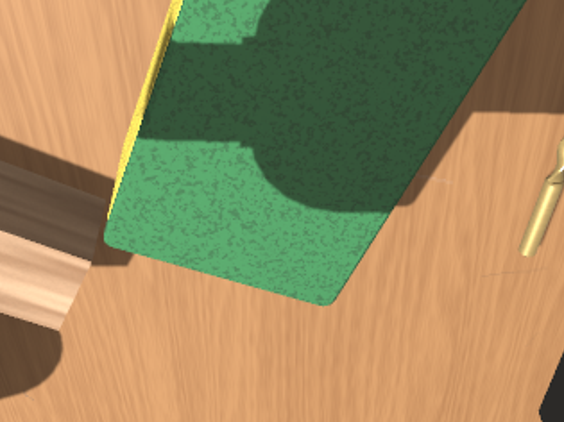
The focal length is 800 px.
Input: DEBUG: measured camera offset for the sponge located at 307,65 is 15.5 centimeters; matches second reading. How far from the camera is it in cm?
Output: 15.5 centimeters
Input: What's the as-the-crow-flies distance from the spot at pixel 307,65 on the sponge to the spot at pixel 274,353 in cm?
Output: 13.3 centimeters
